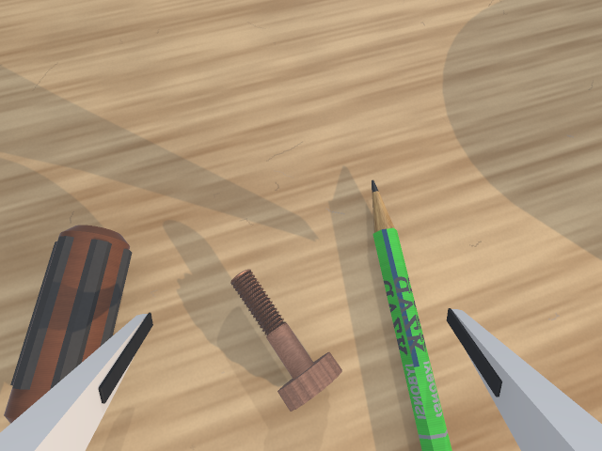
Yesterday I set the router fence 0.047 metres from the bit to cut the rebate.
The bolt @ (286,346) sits 0.111 metres from the camera.
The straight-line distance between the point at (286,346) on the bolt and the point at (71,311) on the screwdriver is 0.062 metres.
